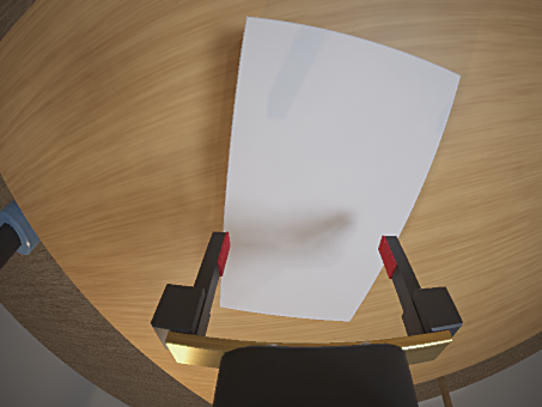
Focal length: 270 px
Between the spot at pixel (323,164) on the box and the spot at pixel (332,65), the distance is 6.4cm.
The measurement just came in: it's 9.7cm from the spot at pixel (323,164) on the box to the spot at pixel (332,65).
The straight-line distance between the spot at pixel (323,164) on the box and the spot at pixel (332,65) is 9.7cm.
